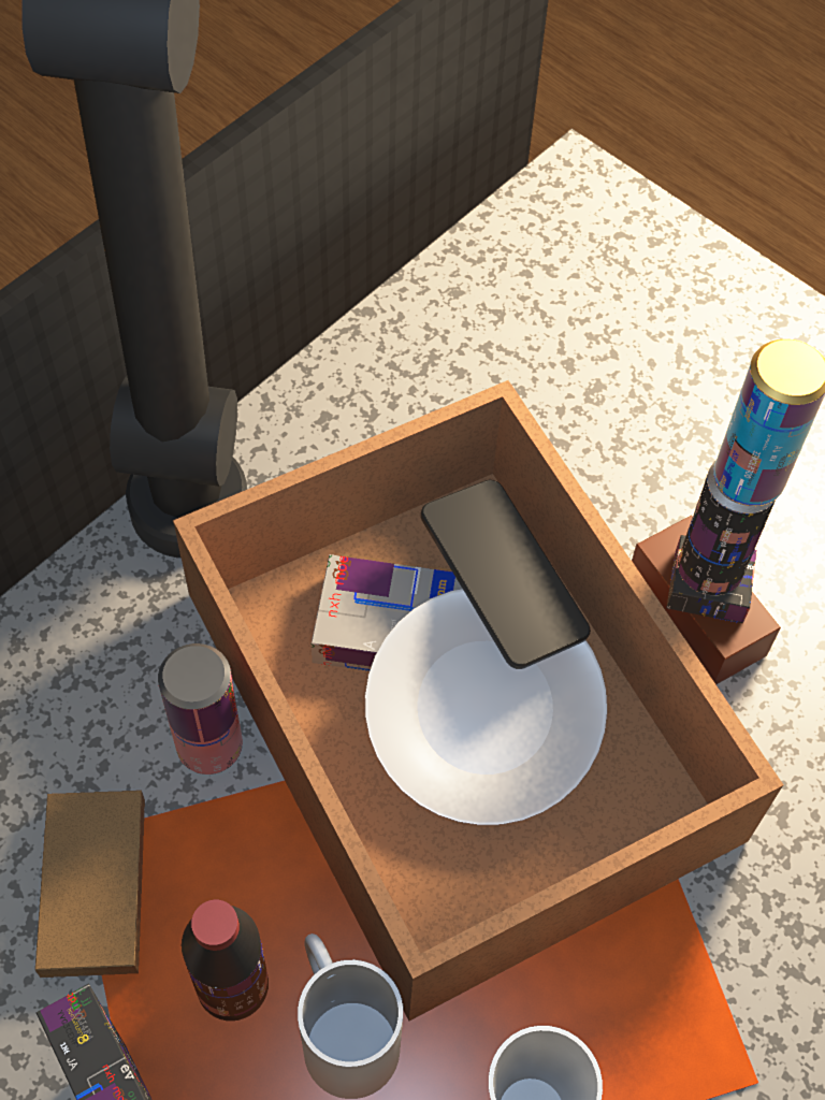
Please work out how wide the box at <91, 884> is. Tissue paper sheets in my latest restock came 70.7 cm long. Around 7.5 cm across.
